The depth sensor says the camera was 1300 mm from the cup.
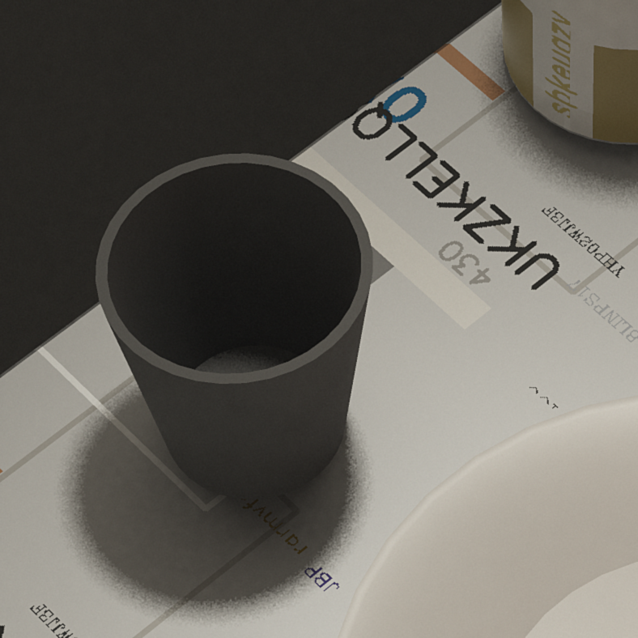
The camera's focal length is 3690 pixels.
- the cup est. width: 87 mm.
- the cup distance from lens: 1300 mm.
